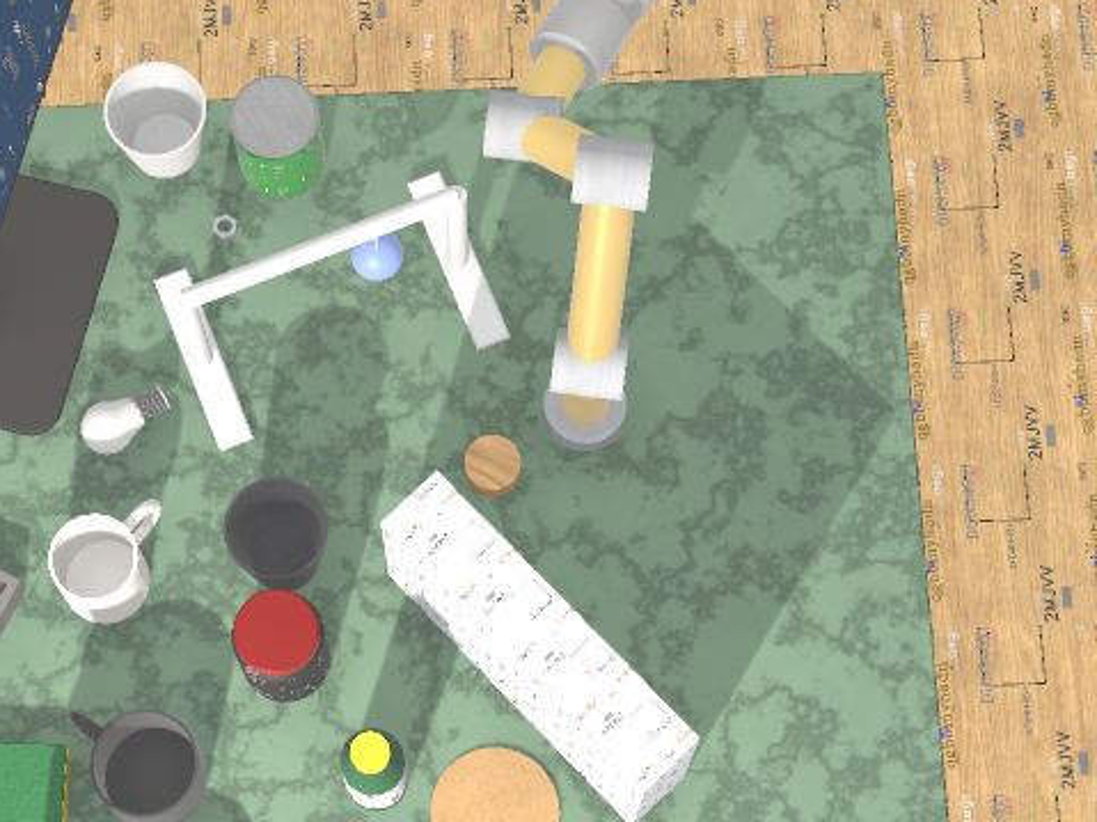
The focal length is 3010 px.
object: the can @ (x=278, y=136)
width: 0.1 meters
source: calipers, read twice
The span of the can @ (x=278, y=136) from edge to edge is 0.1 meters.
